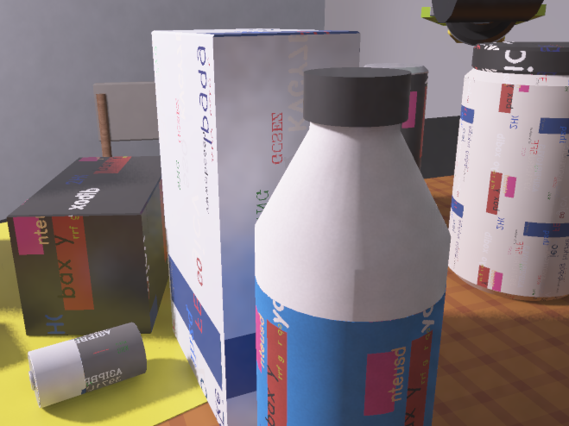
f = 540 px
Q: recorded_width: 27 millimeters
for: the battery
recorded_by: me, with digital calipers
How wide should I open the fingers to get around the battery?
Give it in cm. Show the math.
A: Physical size ~ 2.7 cm, as given
Answer: 2.7 cm
